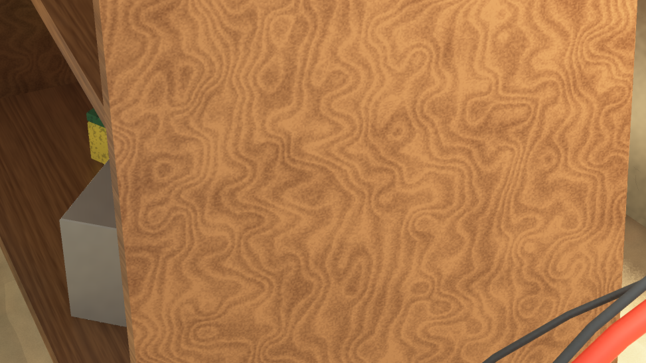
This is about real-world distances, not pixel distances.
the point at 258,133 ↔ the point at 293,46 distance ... 4.3cm
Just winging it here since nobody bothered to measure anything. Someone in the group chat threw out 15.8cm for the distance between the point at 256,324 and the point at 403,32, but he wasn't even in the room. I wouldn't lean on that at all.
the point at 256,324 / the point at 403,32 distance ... 15.3cm
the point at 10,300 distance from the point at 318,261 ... 33.7cm
